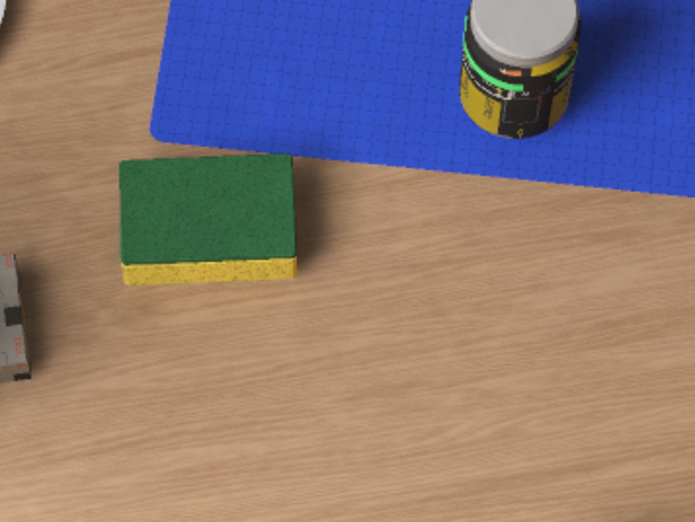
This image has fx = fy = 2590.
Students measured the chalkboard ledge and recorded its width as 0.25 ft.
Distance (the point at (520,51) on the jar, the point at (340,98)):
0.5 ft.
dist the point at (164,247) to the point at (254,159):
0.3 ft.
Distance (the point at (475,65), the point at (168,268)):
0.7 ft.
